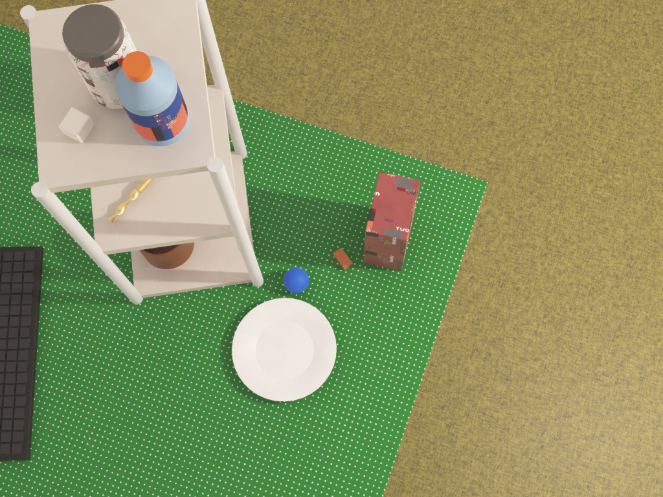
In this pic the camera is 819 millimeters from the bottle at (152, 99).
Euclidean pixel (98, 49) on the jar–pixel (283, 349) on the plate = 552 millimeters
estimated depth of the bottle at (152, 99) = 819 millimeters
